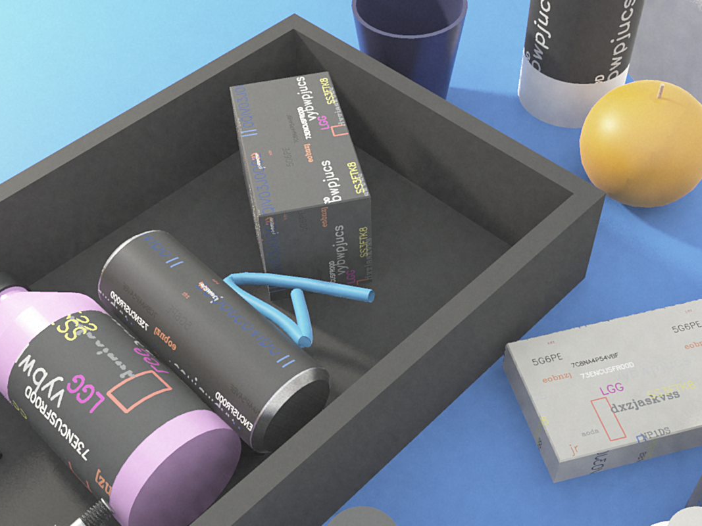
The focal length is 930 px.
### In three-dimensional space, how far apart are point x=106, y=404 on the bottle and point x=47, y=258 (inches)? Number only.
7

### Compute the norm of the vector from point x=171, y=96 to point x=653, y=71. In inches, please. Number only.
34

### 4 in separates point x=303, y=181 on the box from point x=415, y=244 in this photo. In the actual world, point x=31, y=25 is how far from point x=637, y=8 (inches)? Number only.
19

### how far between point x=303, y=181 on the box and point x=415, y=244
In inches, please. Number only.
4

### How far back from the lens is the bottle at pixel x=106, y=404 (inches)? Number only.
17

